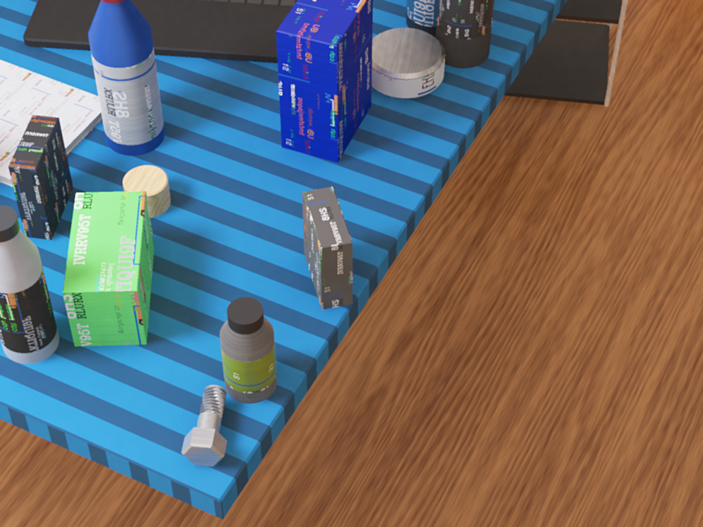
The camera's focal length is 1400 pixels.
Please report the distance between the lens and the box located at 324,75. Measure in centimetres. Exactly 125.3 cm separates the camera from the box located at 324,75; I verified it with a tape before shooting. 125.3 cm
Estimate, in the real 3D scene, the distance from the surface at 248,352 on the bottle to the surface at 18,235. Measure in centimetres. 19.9 cm
